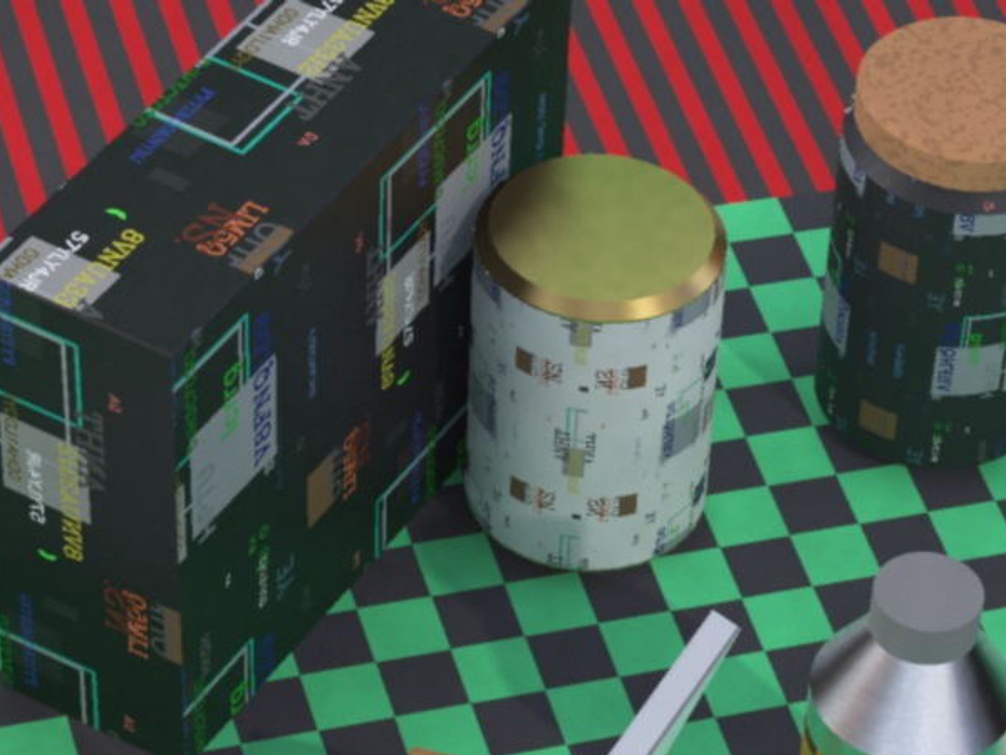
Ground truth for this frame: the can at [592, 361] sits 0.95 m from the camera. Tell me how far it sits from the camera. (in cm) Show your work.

Depth = 95.0 cm, as given
So the depth is 95.0 cm.
